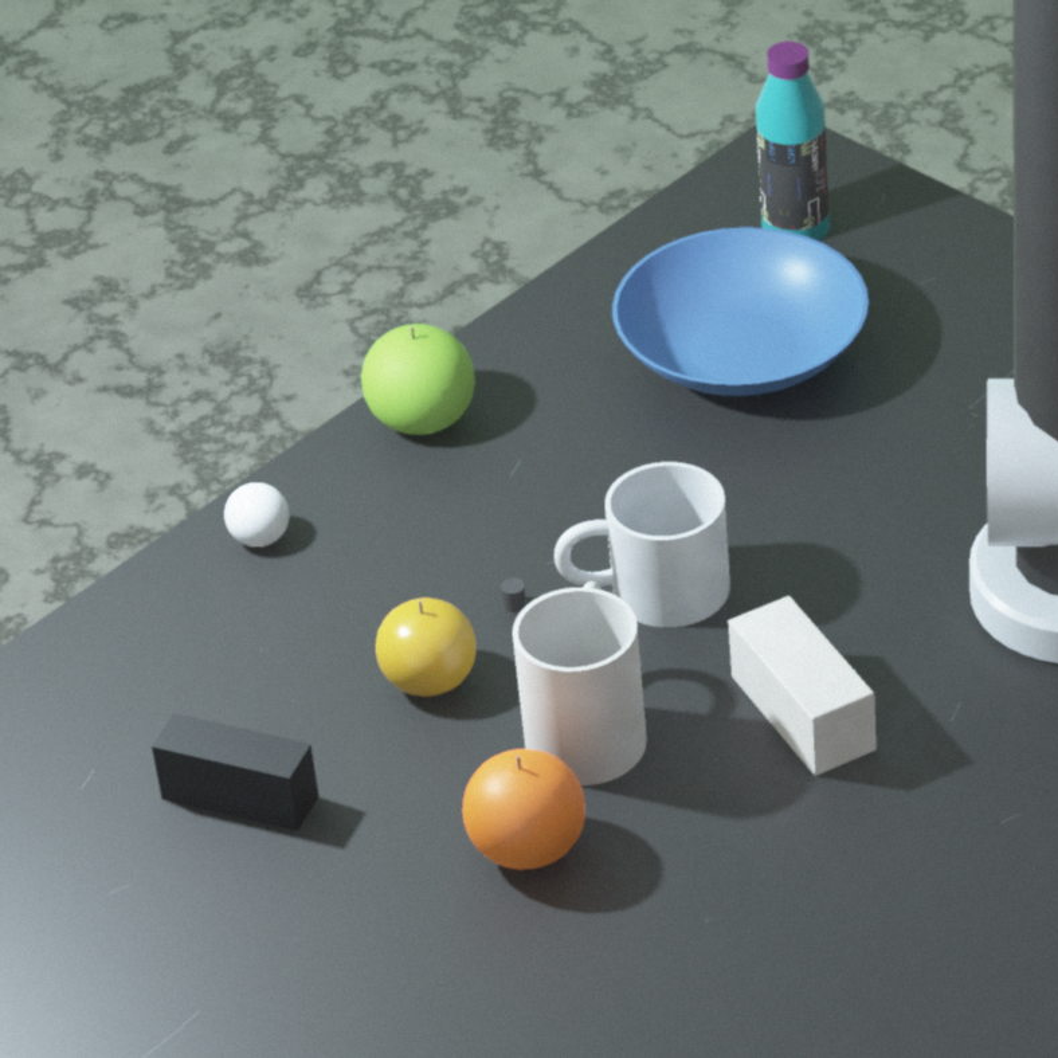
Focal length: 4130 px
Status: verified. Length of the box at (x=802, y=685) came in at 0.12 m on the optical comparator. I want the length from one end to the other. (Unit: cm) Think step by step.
Physical span ≈ 12.0 cm (given)
So the length is 12.0 cm.
